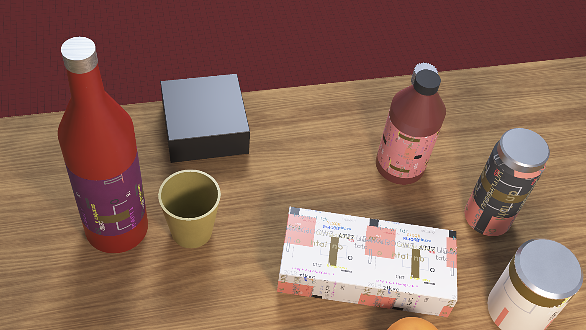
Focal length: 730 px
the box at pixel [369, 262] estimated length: 8 inches.
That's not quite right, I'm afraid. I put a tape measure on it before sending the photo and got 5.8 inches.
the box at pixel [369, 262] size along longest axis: 5.8 inches.
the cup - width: 2 inches.
